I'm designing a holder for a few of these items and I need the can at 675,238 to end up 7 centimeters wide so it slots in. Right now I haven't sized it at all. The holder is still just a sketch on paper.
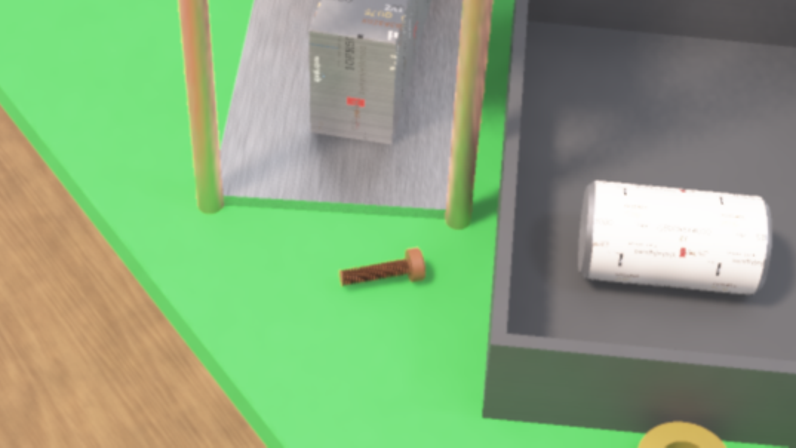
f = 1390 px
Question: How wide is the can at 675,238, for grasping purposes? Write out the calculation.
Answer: Distance from the camera: about 92.2 cm
Endpoints: (670, 285), (680, 190)
Apparent size = sqrt((680 - 670)^2 + (285 - 190)^2) = 96 px
Actual size = distance from the camera * apparent size / focal length = 92.2 * 96 / 1390 = 6.4 cm
